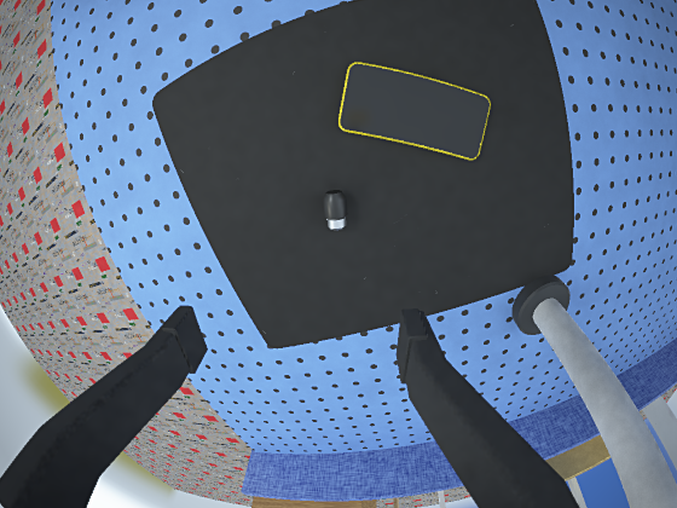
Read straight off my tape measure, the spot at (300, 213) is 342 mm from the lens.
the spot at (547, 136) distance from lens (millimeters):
273
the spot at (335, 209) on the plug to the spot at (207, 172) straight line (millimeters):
169
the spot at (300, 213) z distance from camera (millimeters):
342
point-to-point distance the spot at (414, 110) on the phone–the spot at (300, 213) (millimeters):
176
